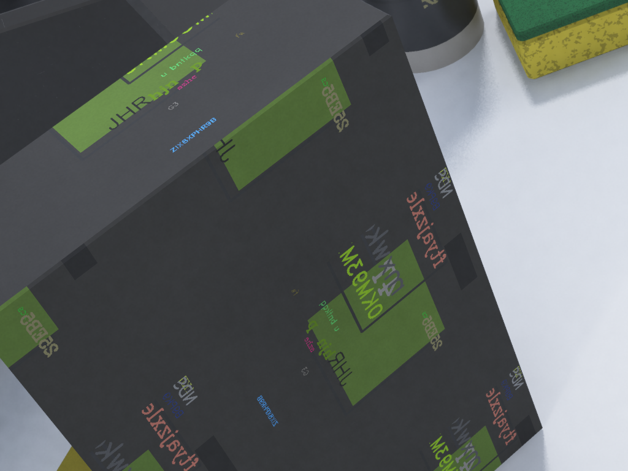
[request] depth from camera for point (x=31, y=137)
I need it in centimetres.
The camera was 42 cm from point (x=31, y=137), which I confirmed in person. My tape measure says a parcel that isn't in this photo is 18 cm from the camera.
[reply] 42
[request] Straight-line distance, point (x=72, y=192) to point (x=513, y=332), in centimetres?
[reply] 18.1
